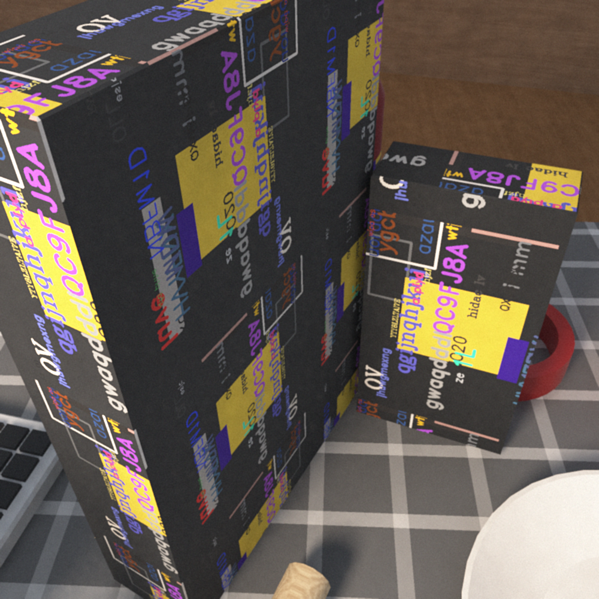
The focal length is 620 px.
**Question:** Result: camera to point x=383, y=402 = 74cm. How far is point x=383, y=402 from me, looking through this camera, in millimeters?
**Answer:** 740mm

